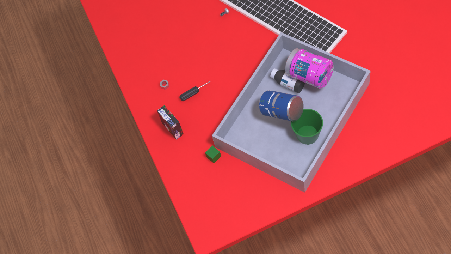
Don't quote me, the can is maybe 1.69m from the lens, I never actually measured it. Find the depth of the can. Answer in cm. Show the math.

Physical size ≈ 7.2 cm
Edge pixels: (278, 118), (283, 92)
Size in pixels = √((283 - 278)² + (118 - 92)²) = 26 px
Focal length ≈ 750 px
Depth = focal length · physical size / size in pixels = 750 · 7.2 / 26 = 207.7 cm
